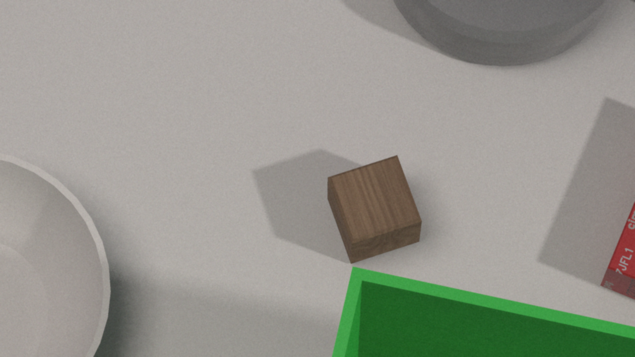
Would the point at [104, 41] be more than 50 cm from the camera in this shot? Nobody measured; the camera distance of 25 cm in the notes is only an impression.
Yes
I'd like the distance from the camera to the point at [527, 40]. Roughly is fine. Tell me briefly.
In camera coordinates, the point at [527, 40] has a depth of 100 cm.
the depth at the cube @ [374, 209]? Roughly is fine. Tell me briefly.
The camera sees the cube @ [374, 209] at a depth of 97 cm.
